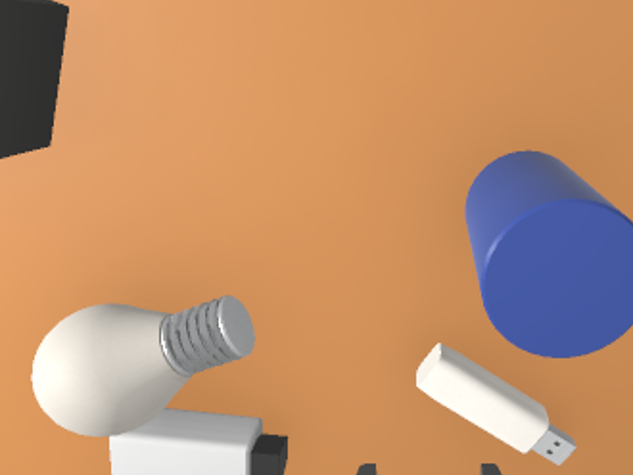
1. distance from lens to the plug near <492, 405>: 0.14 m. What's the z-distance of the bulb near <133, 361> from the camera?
about 0.137 m
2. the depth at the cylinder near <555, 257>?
about 0.089 m
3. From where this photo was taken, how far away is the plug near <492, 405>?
0.14 m
